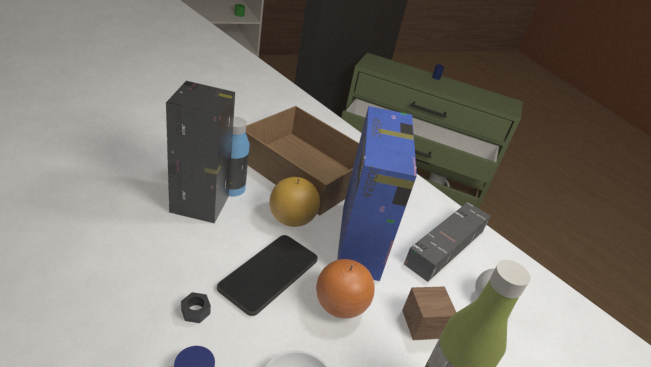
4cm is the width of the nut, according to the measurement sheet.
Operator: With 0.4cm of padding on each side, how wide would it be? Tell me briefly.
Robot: Going by the figure you gave, it's 4.8cm.
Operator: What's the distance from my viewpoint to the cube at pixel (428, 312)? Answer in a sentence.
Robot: Seen from the camera, the cube at pixel (428, 312) lies at a depth of 71.2cm.
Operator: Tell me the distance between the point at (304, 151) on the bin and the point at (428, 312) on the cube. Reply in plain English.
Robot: Straight-line distance, the point at (304, 151) on the bin to the point at (428, 312) on the cube: 48.5cm.
